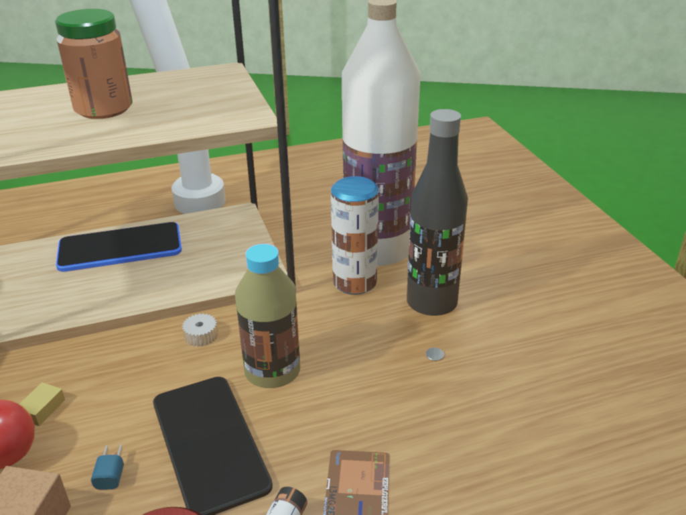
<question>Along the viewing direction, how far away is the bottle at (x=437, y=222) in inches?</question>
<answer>About 29.7 in</answer>
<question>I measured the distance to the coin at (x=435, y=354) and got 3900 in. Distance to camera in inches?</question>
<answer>That 3900 in doesn't fit this picture. I'd estimate 30.3 in.</answer>
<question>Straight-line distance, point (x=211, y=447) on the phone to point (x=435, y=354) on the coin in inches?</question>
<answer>About 10 in</answer>
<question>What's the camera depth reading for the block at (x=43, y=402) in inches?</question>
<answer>About 27.5 in</answer>
